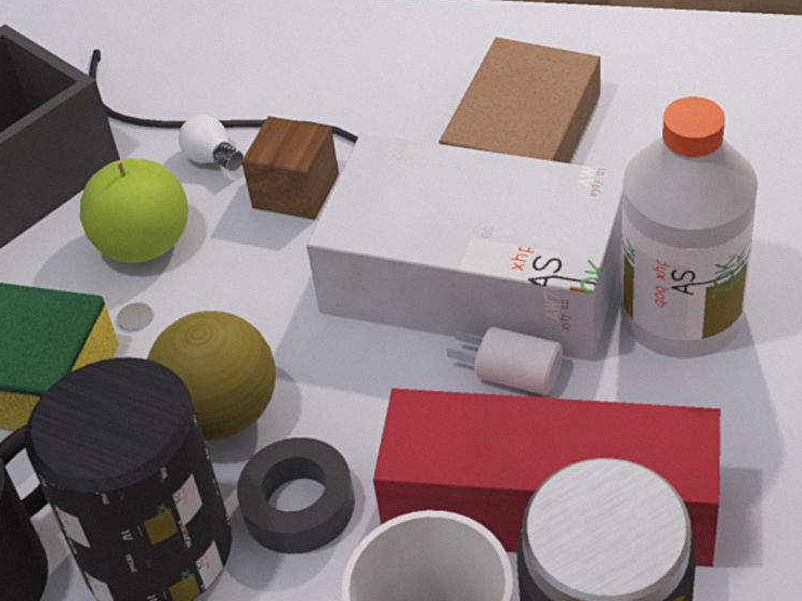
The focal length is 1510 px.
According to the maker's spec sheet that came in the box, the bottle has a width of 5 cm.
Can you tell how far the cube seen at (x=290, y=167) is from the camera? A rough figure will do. ~67 cm
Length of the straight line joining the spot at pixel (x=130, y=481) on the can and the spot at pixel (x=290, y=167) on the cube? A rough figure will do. ~21 cm
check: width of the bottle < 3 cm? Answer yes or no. No
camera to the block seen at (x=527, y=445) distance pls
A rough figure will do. ~55 cm
